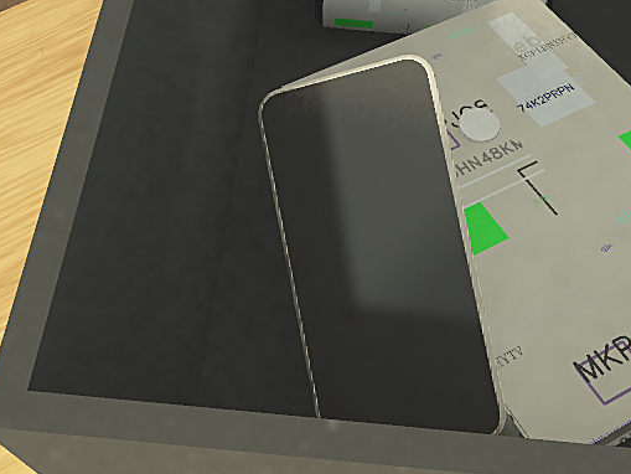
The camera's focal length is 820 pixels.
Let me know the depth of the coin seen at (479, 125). Close to 0.373 m.
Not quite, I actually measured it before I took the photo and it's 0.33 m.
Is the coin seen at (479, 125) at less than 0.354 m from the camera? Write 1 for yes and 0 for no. 1
